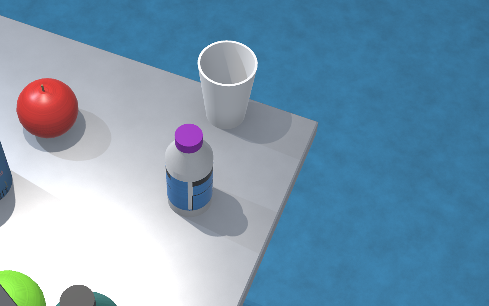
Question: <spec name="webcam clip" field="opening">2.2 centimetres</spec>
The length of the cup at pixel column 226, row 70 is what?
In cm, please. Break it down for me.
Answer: Depth: about 103.0 cm
Edge pixels: (223, 40), (238, 125)
Apparent span = sqrt((238 - 223)^2 + (125 - 40)^2) = 86 px
Focal length: about 840 px
Physical span = depth * apparent span / focal length = 103.0 * 86 / 840 = 10.5 cm
